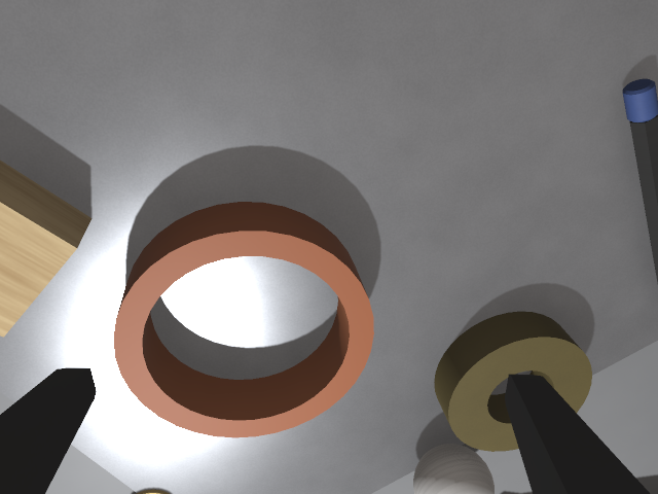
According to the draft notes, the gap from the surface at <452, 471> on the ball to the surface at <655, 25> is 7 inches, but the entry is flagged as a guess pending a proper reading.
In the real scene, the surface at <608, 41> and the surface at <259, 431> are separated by 8 inches, point to point.
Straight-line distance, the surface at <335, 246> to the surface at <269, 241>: 1 inch.
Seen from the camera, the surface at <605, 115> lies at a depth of 8 inches.
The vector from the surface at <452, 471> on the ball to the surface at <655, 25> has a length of 8 inches.
